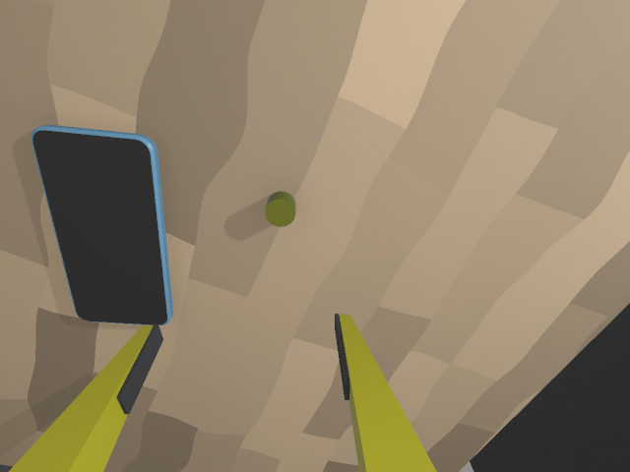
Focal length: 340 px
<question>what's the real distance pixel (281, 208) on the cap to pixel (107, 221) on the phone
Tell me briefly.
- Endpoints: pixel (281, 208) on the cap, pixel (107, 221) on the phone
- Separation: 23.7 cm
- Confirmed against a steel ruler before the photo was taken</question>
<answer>23.7 cm, going by the figure you gave.</answer>
